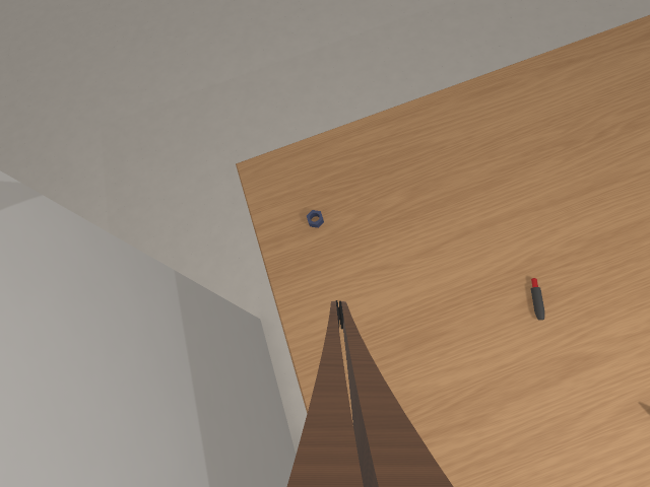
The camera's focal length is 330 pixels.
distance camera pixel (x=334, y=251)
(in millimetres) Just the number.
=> 406
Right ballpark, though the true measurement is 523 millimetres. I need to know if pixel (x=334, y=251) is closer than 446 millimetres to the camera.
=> No
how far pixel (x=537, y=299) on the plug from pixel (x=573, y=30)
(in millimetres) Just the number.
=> 2604
